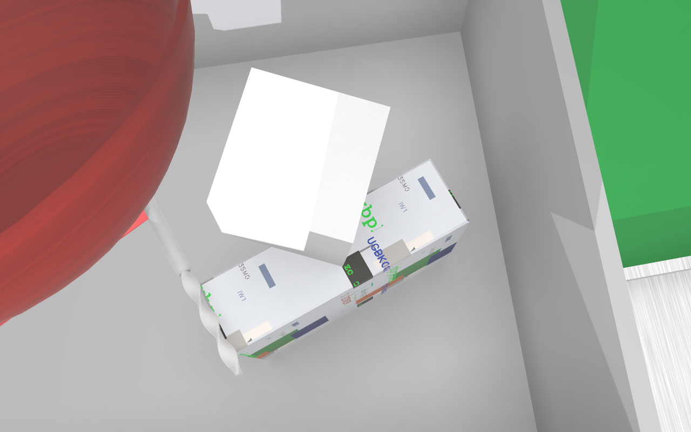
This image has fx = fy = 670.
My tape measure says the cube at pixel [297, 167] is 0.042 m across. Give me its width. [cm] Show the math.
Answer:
Physical size = 4.2 cm (given)
There's nothing to calculate: the width is 4.2 cm.
